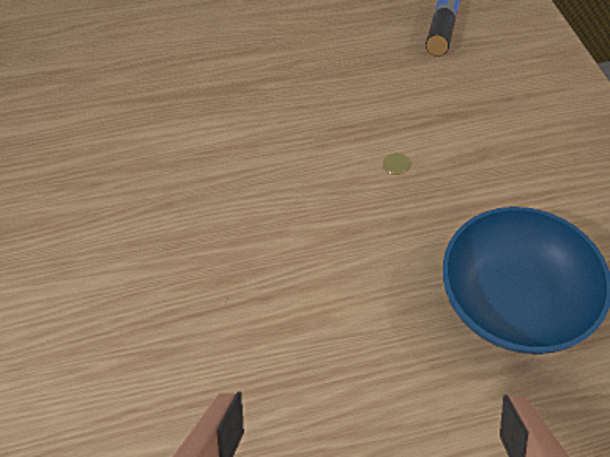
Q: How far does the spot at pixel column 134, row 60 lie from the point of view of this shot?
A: 48 centimeters
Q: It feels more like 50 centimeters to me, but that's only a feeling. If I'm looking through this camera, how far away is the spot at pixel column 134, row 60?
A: 48 centimeters
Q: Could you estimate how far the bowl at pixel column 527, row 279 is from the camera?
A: 30 centimeters
